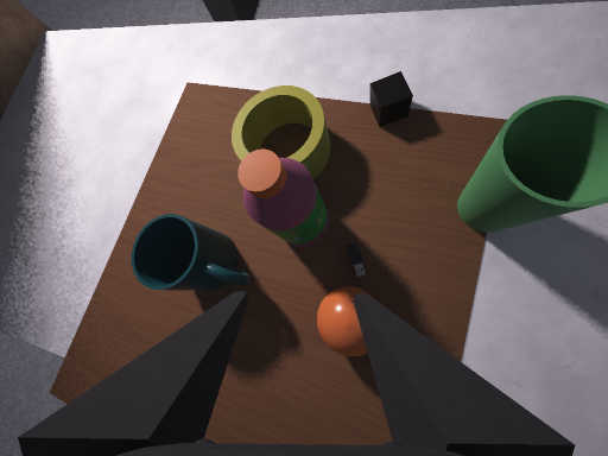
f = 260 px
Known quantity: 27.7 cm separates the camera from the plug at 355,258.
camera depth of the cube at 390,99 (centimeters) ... 28.9
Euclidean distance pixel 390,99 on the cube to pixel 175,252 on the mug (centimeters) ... 30.5
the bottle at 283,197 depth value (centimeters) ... 20.1
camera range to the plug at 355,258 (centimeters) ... 27.7
